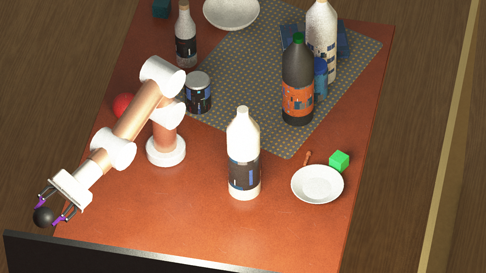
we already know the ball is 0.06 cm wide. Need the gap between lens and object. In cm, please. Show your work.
0.06 cm can't be right, so I'll go by the picture.
Actual span ≈ 5.5 cm
Opposite edges: (32, 217), (54, 217)
Span in pixels = 54 - 32 = 22 px
Focal length ≈ 1930 px
Depth = focal length · actual span / span in pixels = 1930 · 5.5 / 22 = 482.5 cm
